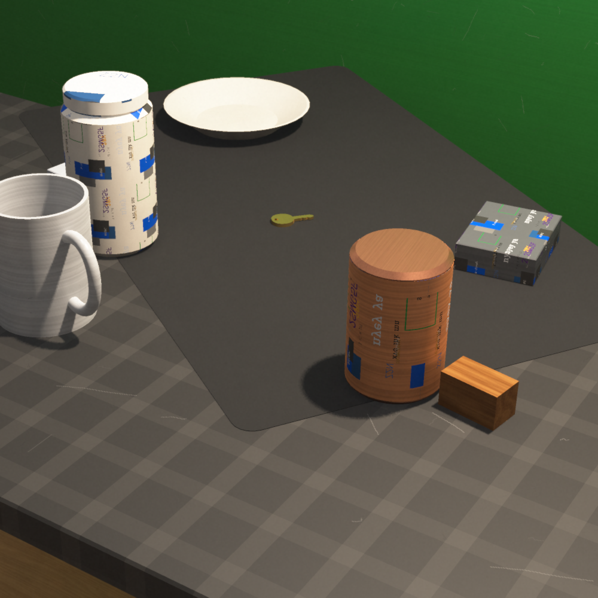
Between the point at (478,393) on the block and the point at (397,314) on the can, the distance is 81 mm.
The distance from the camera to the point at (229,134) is 1301 mm.
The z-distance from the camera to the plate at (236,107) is 1390 mm.
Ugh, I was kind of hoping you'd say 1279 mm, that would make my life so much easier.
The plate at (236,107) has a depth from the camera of 1390 mm.
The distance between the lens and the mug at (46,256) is 945 mm.
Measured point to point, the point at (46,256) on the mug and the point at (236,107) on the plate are 496 mm apart.
